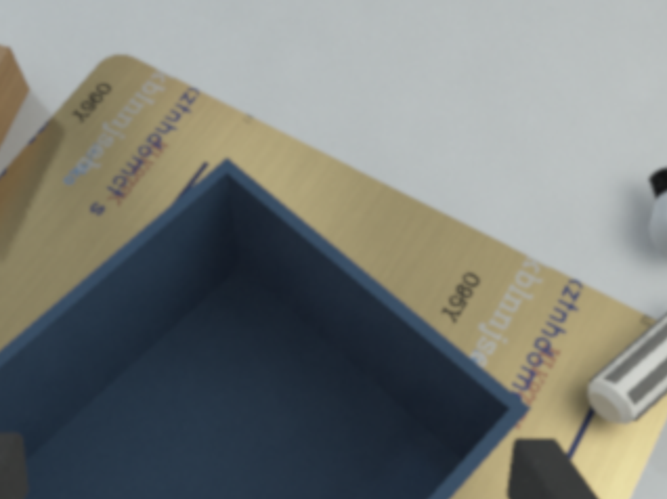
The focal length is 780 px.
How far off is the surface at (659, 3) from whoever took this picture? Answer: about 422 mm
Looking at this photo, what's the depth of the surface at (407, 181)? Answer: about 366 mm
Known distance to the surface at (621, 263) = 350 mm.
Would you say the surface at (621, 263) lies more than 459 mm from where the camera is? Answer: no
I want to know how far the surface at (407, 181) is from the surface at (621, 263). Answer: about 99 mm
